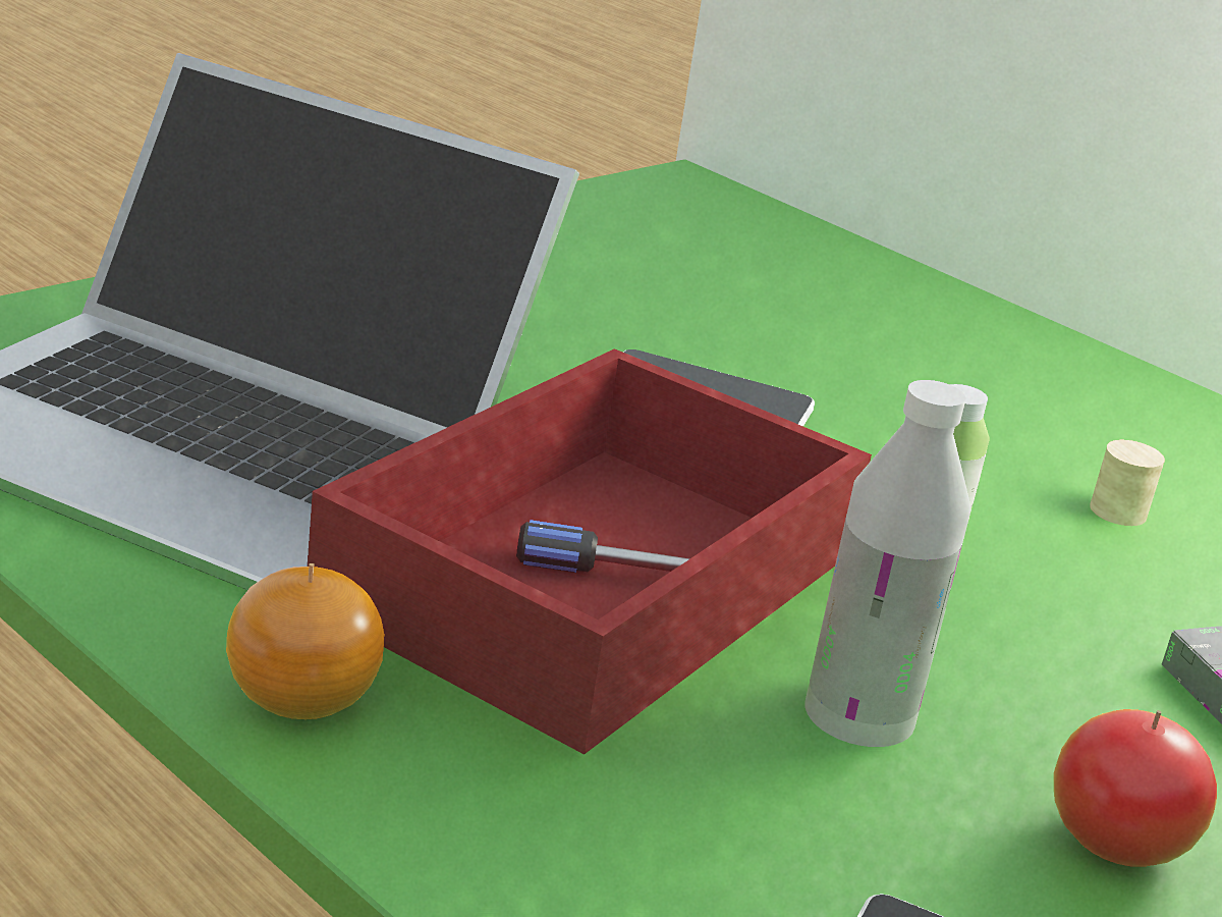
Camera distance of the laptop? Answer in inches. Approximately 51.5 in.
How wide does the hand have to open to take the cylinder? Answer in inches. Approximately 1.5 in.
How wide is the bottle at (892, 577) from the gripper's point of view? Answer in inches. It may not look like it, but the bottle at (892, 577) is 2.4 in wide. 2.4 in.
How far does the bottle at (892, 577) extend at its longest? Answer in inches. Approximately 8.1 in.
